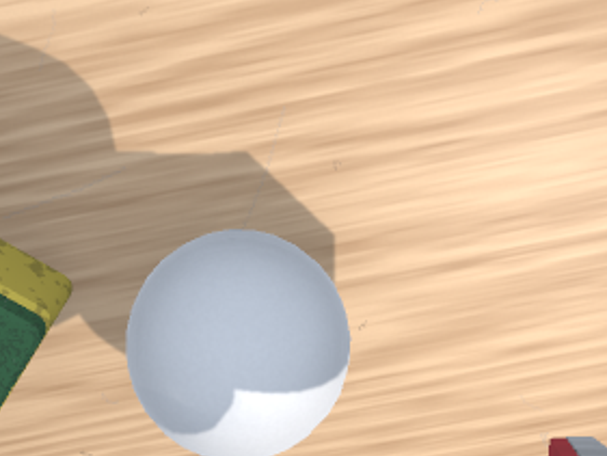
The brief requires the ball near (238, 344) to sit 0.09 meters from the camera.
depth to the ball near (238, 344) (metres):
0.11
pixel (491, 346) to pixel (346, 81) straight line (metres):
0.07
